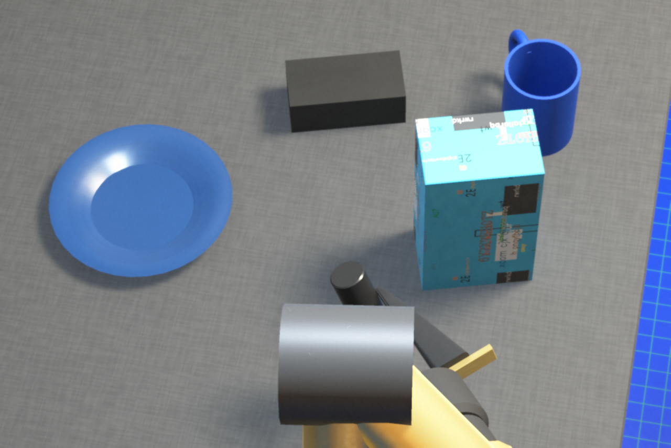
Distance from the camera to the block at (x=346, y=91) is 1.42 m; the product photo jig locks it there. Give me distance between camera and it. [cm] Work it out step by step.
Distance = 142.0 cm (from the question)
There's nothing to calculate: the depth is 142.0 cm.
